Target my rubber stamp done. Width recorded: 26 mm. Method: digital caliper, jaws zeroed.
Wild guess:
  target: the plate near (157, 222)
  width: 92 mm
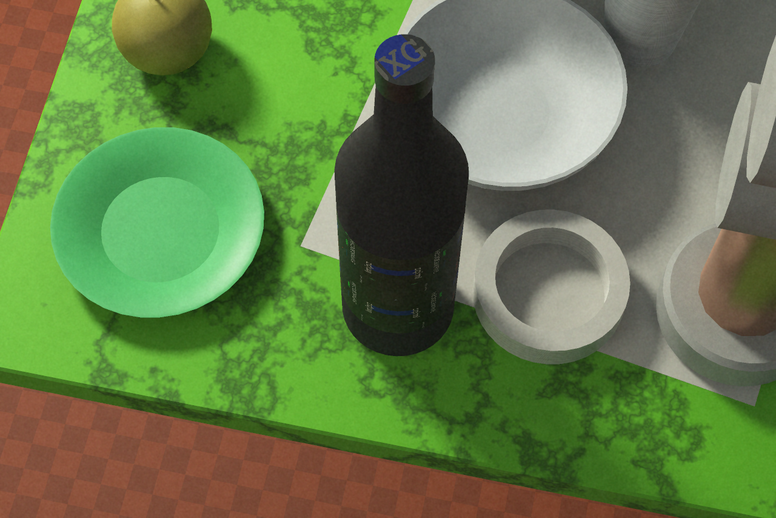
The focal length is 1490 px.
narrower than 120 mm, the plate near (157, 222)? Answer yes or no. No.
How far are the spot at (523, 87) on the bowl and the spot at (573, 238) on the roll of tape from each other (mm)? 131 mm.
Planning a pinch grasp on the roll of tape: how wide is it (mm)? 103 mm.
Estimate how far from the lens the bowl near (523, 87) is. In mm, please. 1077 mm.
